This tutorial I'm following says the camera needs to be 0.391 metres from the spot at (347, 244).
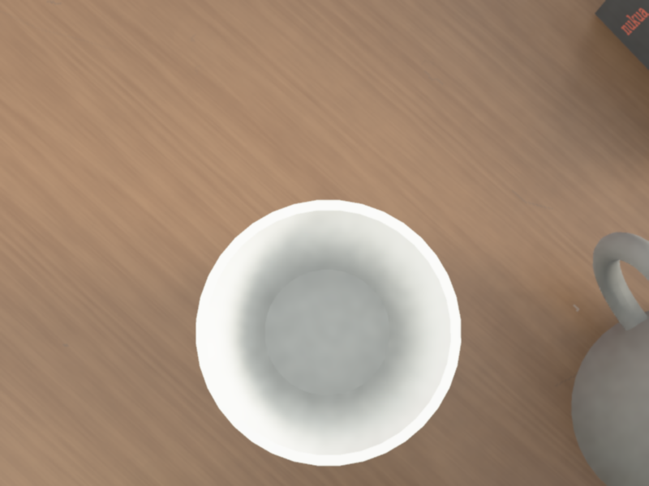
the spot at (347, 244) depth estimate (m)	0.372
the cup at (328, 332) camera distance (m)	0.425
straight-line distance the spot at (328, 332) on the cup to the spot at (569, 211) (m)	0.113
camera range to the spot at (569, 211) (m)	0.433
